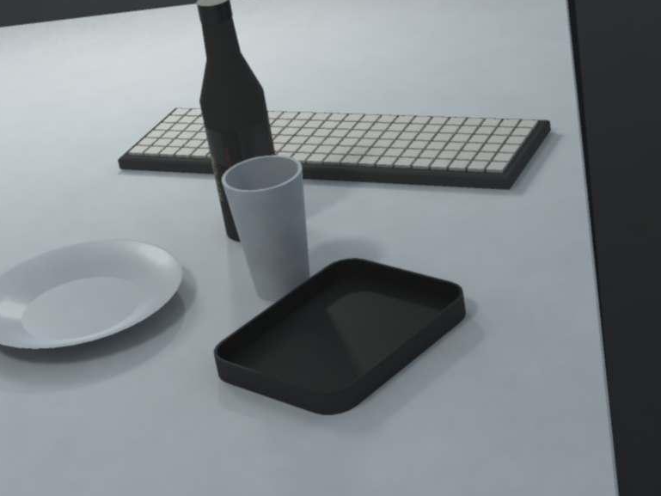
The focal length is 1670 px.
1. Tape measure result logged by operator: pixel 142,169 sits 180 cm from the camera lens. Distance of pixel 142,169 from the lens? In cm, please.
180 cm
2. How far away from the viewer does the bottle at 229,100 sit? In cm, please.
155 cm
